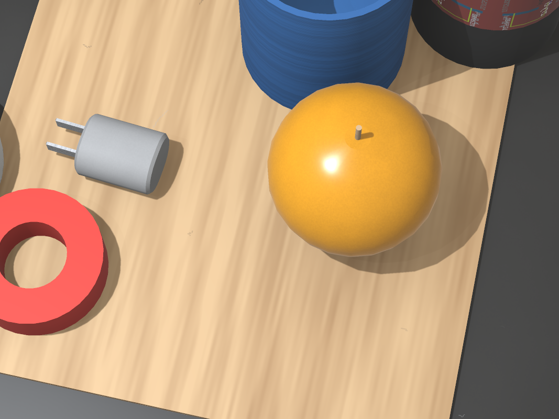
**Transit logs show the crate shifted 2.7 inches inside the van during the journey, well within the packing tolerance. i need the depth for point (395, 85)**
27 inches

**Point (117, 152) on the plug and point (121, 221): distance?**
1.4 inches

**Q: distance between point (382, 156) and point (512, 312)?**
4.2 inches

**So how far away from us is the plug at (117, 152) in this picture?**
25.5 inches

